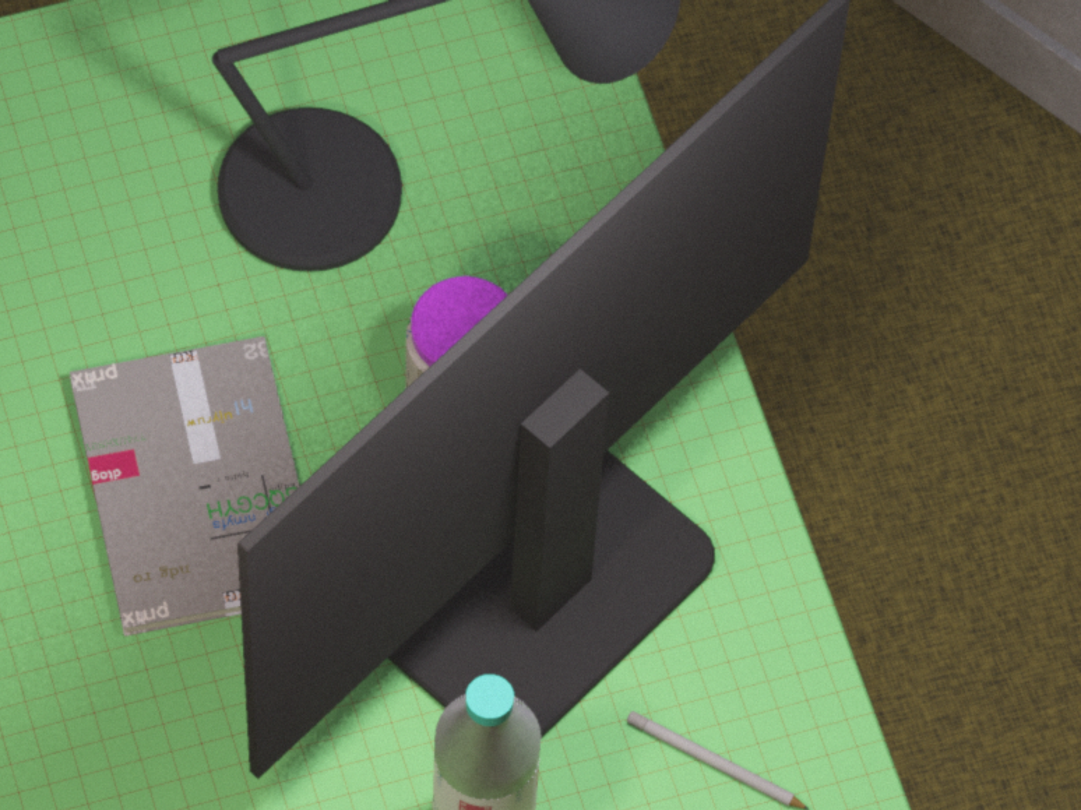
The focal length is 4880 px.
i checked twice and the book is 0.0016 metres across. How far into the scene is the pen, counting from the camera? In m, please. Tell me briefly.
About 3.29 metres from the camera.

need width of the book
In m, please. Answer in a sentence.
0.0016 metres can't be right. It looks like about 0.14 metres.

